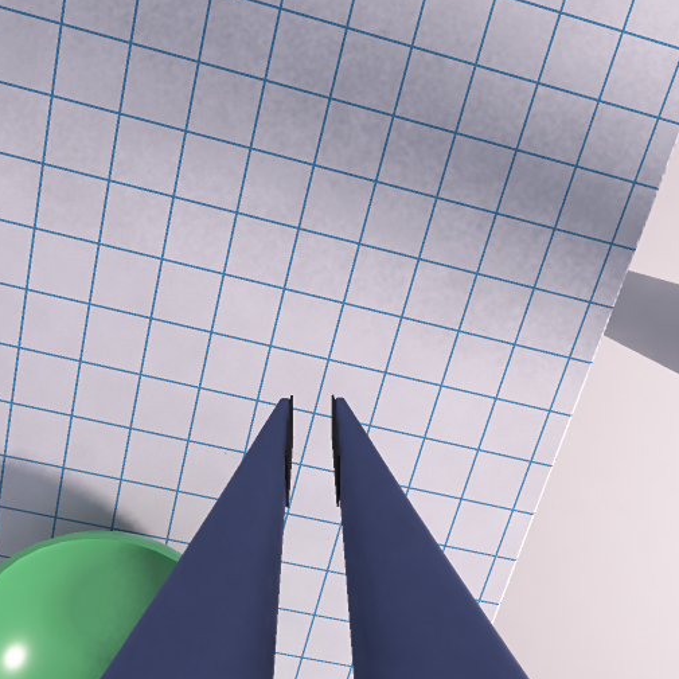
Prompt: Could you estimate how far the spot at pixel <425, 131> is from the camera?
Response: 0.232m

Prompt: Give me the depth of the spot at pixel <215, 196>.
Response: 0.234m

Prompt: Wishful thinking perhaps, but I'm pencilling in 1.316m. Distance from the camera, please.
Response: 0.234m

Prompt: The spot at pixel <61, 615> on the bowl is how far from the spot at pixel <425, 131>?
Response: 0.283m

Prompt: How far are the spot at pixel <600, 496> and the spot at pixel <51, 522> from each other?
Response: 1.238m

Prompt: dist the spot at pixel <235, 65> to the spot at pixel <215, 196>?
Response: 0.052m

